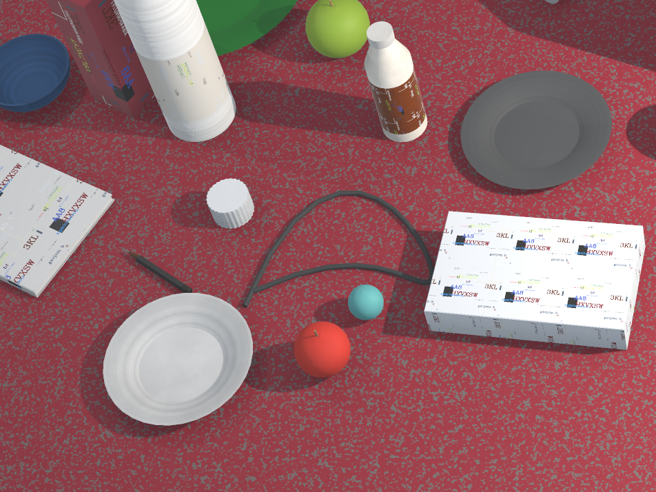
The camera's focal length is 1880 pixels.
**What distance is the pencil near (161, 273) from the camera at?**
7.2 feet.

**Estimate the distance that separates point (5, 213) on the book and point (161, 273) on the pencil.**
0.8 feet.

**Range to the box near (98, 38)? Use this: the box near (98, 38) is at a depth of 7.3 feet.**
7.3 feet.

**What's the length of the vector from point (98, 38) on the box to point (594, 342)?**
2.3 feet.

